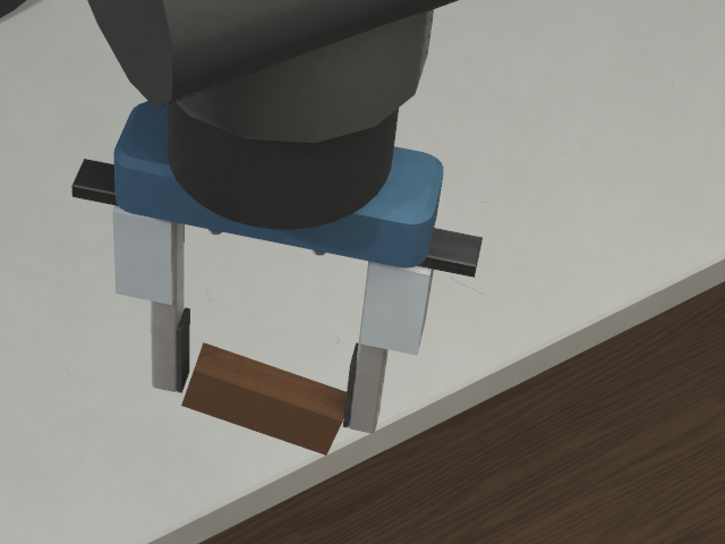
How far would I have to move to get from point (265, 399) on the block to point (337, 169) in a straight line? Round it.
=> about 14 centimetres
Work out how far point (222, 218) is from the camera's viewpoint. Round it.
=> about 54 centimetres
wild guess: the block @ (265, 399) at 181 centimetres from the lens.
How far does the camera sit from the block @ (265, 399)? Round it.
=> about 61 centimetres
